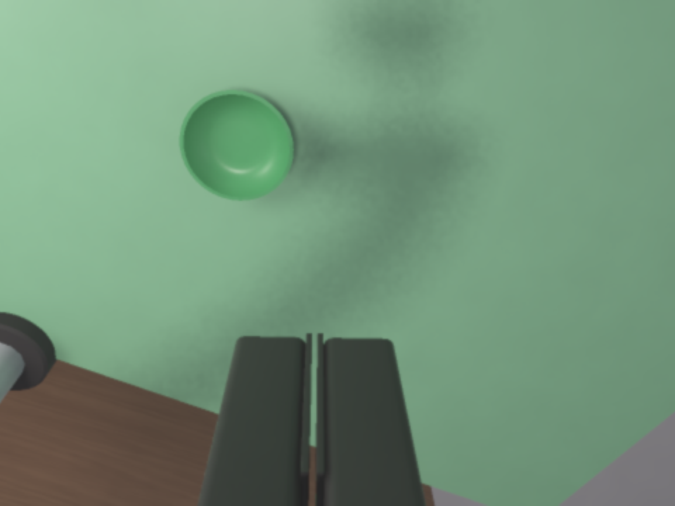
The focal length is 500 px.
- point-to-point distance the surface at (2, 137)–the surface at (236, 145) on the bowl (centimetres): 18.9
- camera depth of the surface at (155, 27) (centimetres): 34.8
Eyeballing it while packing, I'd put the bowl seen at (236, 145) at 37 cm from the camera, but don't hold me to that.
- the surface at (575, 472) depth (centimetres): 61.1
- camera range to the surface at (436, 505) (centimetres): 196.4
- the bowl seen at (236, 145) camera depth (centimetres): 39
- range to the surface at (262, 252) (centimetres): 44.4
